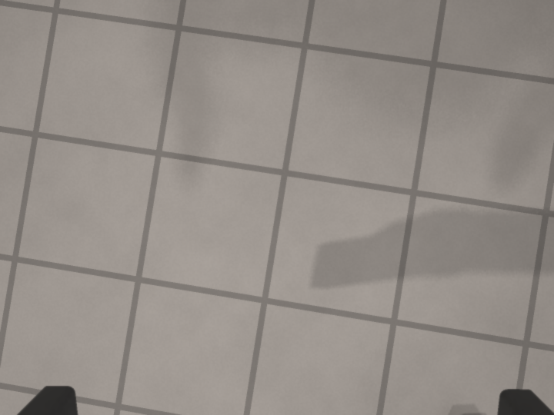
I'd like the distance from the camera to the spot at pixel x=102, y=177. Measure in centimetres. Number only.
16.8
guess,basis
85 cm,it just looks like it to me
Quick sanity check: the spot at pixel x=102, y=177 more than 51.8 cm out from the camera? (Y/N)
N
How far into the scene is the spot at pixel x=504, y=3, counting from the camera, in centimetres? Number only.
16.4
